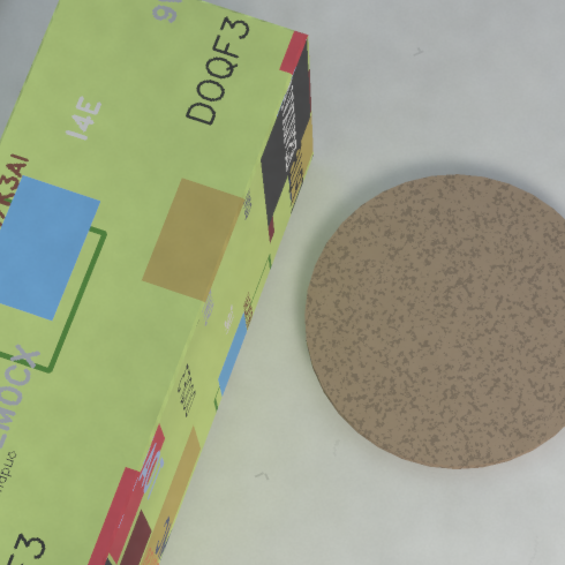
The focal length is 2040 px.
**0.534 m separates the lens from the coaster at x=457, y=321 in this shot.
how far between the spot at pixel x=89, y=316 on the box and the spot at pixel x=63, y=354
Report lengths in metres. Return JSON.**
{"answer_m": 0.01}

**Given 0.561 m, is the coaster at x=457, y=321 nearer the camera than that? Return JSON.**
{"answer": true}

